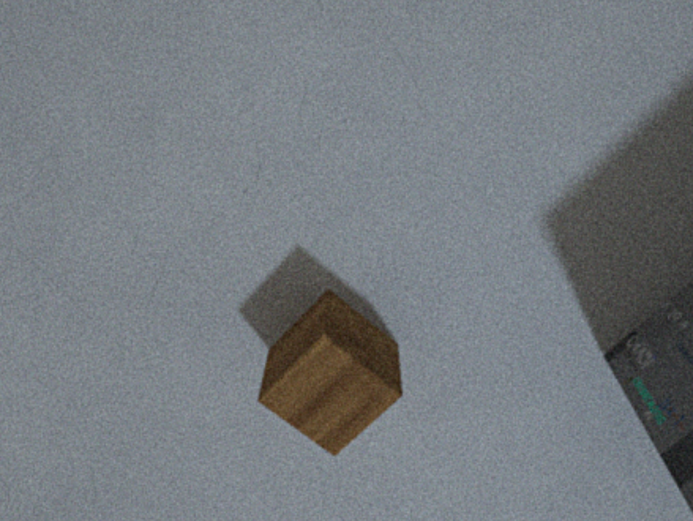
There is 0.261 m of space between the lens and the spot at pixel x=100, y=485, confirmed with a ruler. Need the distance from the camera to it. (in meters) 0.261 m.
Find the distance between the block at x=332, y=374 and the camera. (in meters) Approximately 0.206 m.
